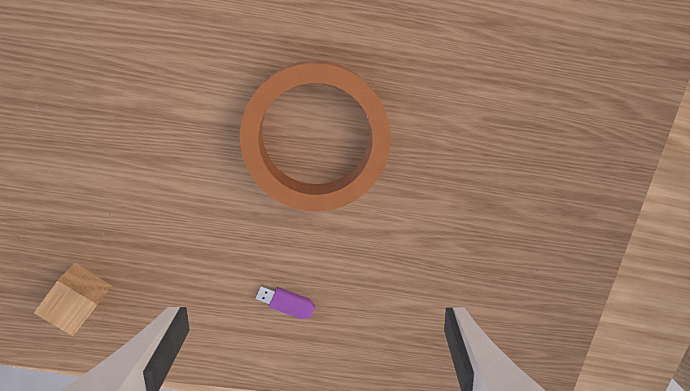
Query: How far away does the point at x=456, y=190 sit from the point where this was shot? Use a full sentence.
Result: Seen from the camera, the point at x=456, y=190 lies at a depth of 15.1 inches.
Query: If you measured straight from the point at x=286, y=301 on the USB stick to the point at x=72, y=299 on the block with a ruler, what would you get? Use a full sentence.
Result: The direct distance between the point at x=286, y=301 on the USB stick and the point at x=72, y=299 on the block works out to 6 inches.
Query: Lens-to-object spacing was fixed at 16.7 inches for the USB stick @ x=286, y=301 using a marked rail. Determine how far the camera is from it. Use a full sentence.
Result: The depth at the USB stick @ x=286, y=301 is 16.7 inches.
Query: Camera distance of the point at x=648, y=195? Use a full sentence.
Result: The distance from the camera to the point at x=648, y=195 is 16.4 inches.
